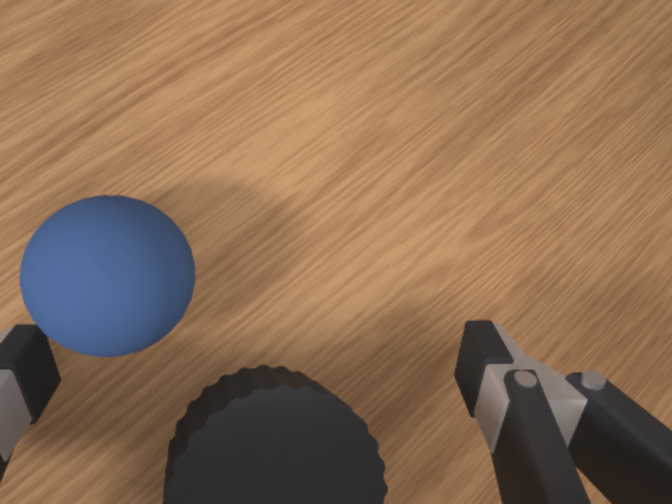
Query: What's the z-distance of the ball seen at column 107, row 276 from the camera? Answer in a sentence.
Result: The depth is 9.8 cm.
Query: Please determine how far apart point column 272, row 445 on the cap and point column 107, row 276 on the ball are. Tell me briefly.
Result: Estimated: 5.6 cm.
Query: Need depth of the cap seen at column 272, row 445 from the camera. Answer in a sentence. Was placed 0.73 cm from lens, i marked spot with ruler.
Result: I think there's been a mix-up: it looks like 11.6 cm, not 0.73 cm.
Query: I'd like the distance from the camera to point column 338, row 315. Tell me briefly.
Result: Somewhere near 15.5 cm.
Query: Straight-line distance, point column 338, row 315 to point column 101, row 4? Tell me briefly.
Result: About 11.8 cm, straight-line.
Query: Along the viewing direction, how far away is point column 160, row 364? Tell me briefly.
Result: 13.7 cm or so.
